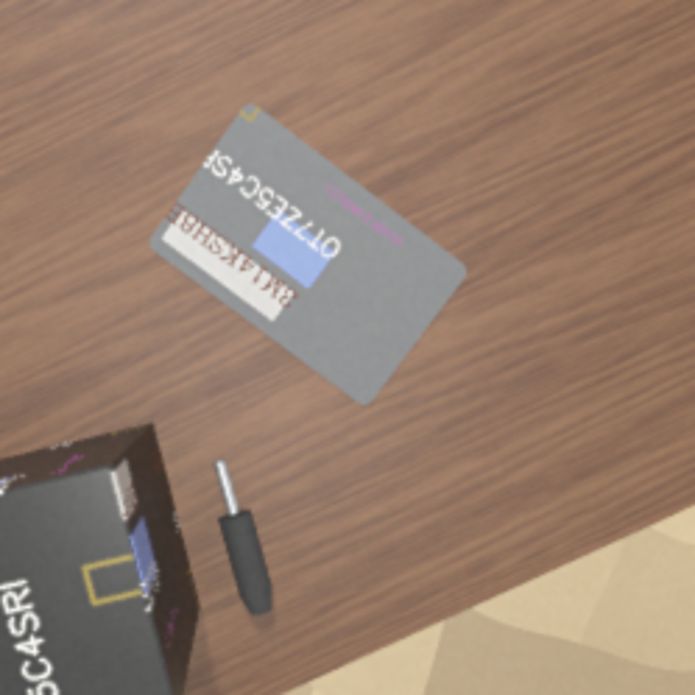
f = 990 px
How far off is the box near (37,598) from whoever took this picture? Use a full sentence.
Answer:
The scene depth at the box near (37,598) is 21.8cm.
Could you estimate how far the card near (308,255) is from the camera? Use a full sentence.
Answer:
Measured from the camera, the card near (308,255) is 31.3cm away.
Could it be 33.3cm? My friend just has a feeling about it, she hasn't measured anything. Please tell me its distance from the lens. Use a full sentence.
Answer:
The range from the camera to the card near (308,255) is 31.3cm.
